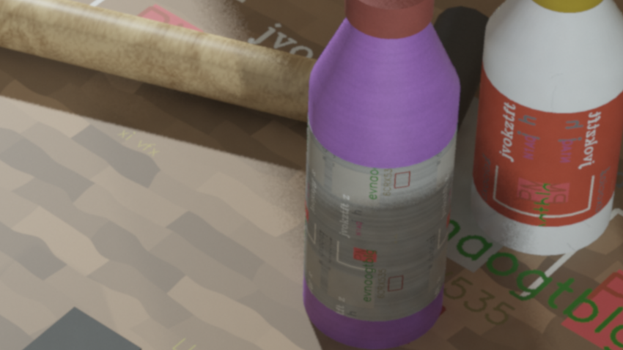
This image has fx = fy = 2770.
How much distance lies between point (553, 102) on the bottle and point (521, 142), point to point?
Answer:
~2.5 centimetres
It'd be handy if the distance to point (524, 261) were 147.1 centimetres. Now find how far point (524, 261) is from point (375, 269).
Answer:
~8.6 centimetres
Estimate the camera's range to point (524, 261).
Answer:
~104.4 centimetres
